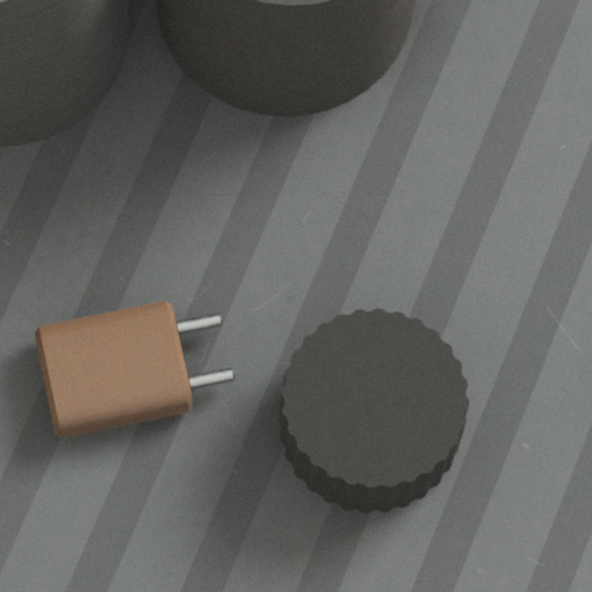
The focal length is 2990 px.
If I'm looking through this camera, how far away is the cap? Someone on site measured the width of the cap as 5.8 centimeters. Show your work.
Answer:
Physical span = 5.8 cm (given)
Edge pixels: (281, 394), (463, 427)
Span in the image = sqrt((463 - 281)^2 + (427 - 394)^2) = 185 px
Depth = focal length * physical span / span in the image = 2990 * 5.8 / 185 = 93.7 cm
